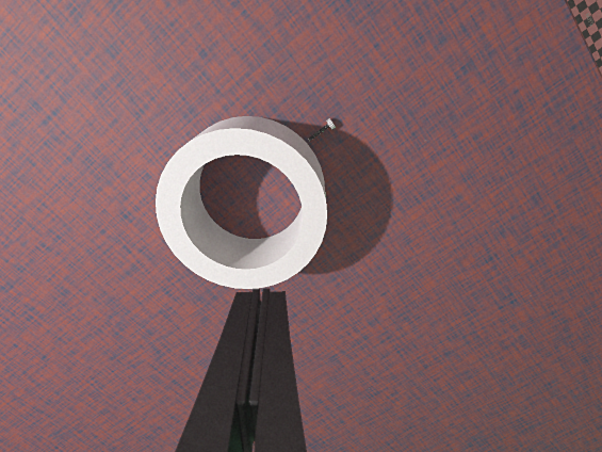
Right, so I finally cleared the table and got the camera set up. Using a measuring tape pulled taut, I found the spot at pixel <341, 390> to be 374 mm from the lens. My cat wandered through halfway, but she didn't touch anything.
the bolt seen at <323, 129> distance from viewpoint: 279 mm
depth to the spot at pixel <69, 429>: 400 mm
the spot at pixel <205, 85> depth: 275 mm
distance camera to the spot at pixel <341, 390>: 374 mm
